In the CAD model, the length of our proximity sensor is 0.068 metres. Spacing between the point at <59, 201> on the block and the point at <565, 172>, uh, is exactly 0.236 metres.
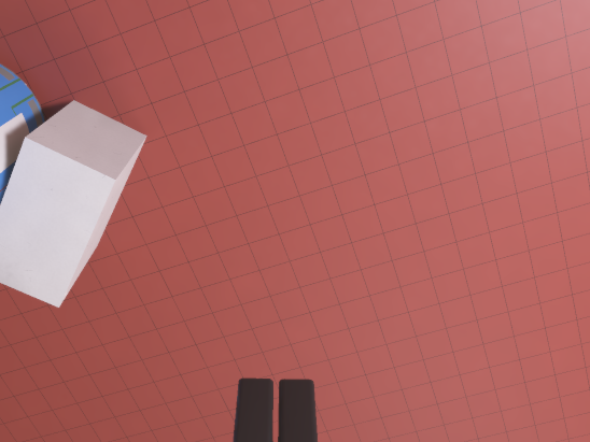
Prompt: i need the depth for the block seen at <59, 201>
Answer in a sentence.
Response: The camera is 0.24 metres from the block seen at <59, 201>.

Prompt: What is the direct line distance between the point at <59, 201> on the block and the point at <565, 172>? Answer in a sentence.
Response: That's given as 0.236 metres.

